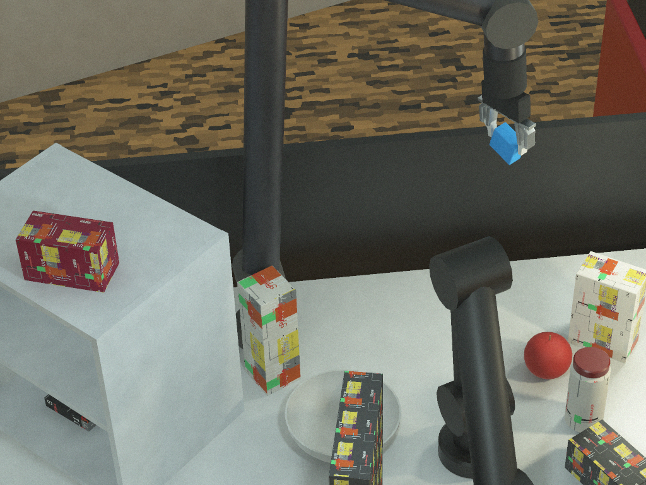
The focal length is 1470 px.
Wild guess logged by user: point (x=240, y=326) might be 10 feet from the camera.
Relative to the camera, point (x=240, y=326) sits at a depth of 8 feet.
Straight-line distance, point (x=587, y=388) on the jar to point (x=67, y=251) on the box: 3 feet.
